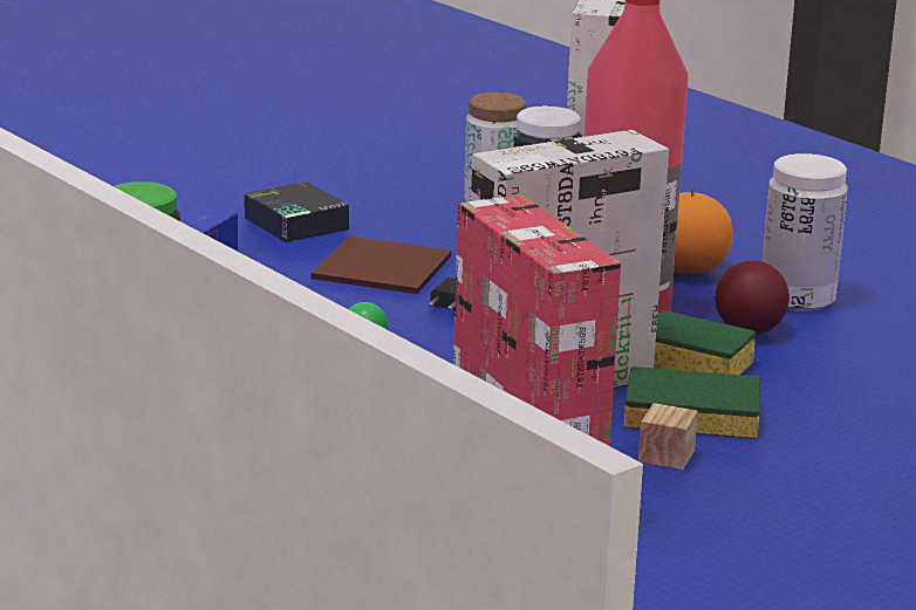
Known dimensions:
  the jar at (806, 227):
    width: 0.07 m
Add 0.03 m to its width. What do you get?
0.1 m
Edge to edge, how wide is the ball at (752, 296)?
0.07 m
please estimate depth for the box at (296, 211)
2.17 m
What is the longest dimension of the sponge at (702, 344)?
0.09 m
